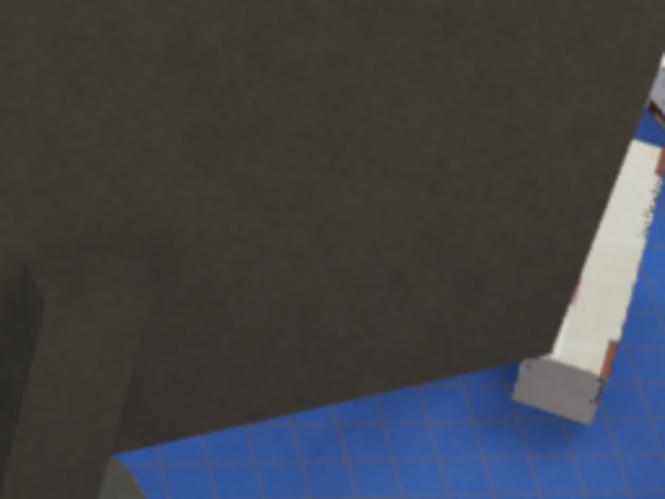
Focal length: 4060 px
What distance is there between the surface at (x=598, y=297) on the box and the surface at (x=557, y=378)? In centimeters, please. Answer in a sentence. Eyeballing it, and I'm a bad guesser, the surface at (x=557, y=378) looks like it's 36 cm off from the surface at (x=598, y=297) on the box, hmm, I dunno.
Taking depth into account, the surface at (x=598, y=297) on the box and the surface at (x=557, y=378) are 6 cm apart.

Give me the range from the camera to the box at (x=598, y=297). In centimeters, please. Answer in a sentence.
Relative to the camera, the box at (x=598, y=297) sits at a depth of 223 cm.

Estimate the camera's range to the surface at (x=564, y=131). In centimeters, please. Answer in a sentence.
The distance between the lens and the surface at (x=564, y=131) is 194 cm.

